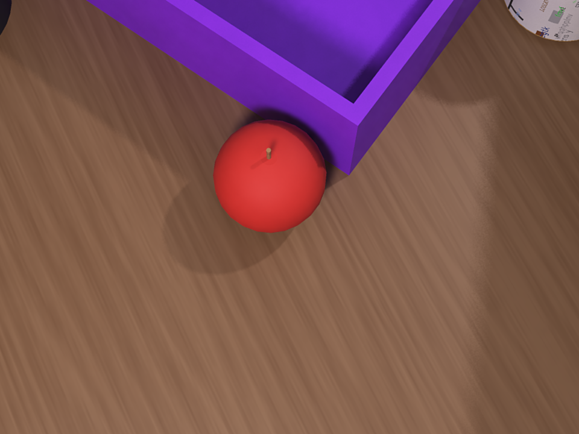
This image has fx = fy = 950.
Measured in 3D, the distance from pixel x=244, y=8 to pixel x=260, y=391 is 0.244 m.
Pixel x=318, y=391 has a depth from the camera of 0.537 m.
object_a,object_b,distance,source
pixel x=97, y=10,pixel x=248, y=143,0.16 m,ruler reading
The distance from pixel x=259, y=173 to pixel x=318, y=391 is 0.125 m.
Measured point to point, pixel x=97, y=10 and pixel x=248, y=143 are 0.16 m apart.
